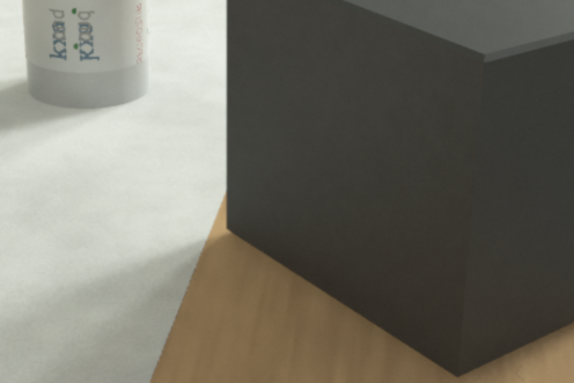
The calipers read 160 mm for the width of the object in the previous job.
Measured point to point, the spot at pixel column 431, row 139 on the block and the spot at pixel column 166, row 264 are 107 mm apart.
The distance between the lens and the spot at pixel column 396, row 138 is 327 mm.
